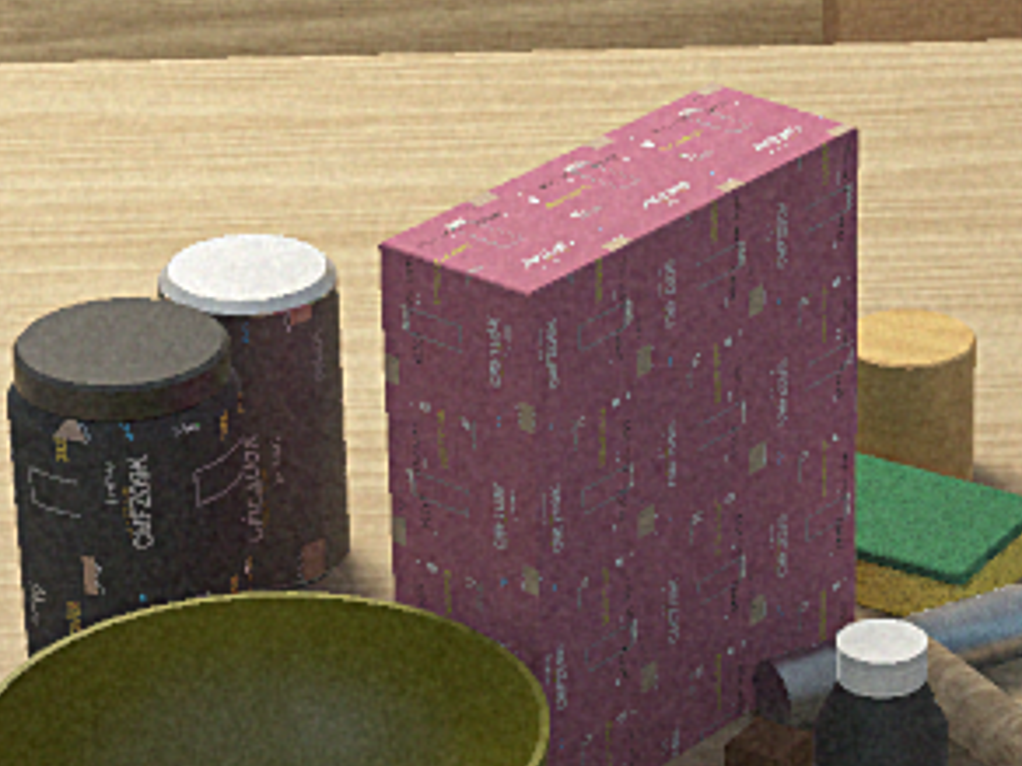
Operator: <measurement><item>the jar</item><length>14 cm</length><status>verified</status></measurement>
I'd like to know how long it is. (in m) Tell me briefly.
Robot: 0.14 m, as you mentioned.
